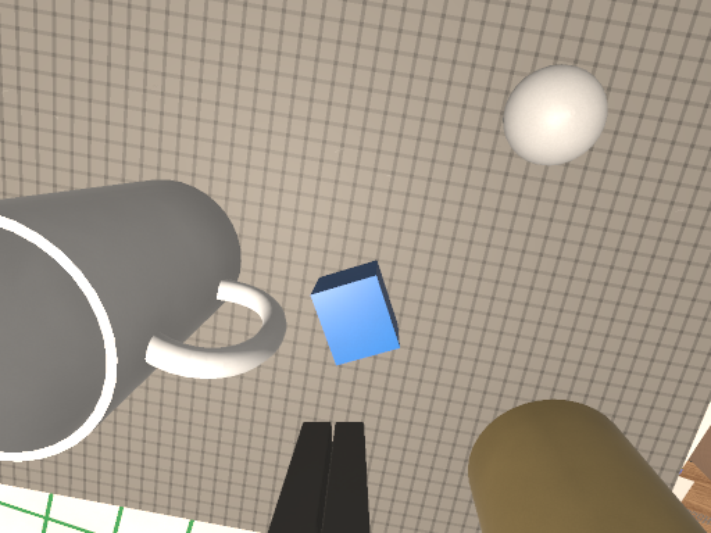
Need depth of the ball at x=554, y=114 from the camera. 16.9cm.
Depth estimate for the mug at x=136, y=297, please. 13.4cm.
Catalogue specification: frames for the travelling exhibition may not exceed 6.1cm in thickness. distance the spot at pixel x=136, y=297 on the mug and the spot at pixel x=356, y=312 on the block 9.6cm.
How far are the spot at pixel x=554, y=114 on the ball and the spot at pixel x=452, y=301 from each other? 10.1cm.
